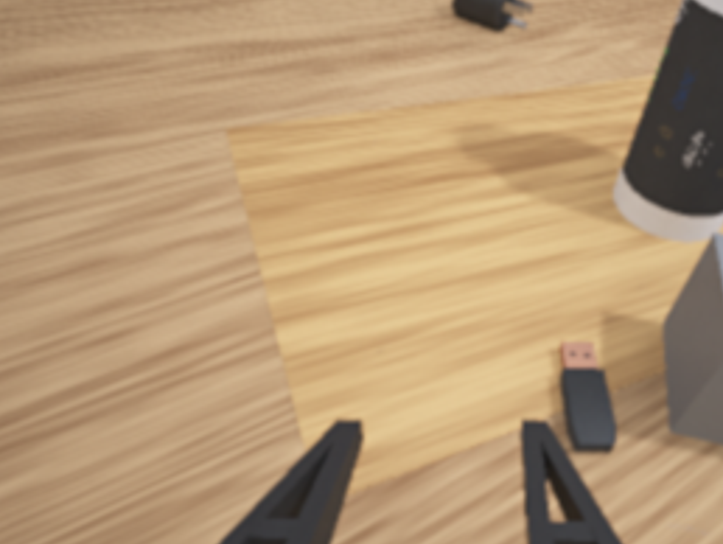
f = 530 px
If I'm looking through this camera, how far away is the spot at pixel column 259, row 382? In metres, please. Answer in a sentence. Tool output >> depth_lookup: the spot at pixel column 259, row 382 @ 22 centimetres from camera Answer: The depth of the spot at pixel column 259, row 382 is 0.22 metres.
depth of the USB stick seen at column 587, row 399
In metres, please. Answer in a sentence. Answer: The USB stick seen at column 587, row 399 has a depth from the camera of 0.19 metres.
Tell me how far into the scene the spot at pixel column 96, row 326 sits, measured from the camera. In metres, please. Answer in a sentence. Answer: In camera coordinates, the spot at pixel column 96, row 326 has a depth of 0.246 metres.
